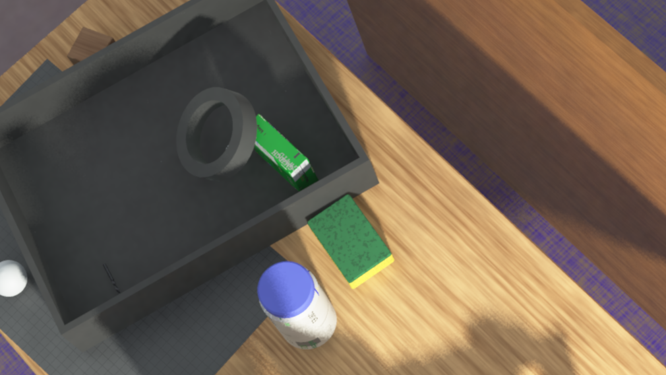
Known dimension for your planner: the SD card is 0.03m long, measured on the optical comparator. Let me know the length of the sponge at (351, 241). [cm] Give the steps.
Depth ≈ 189.3 cm
Edge pixels: (327, 207), (374, 274)
Span in the image = √((374 - 327)² + (274 - 207)²) = 82 px
Focal length ≈ 1640 px
Physical span = depth × span in the image / focal length = 189.3 × 82 / 1640 = 9.5 cm
